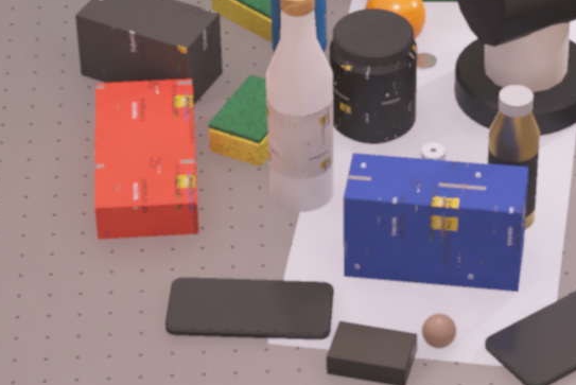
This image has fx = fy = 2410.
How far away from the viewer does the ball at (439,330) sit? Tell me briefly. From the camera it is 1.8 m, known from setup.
Depth: 1.8 m.

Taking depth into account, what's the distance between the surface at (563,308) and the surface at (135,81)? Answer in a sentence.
I get 0.44 m.

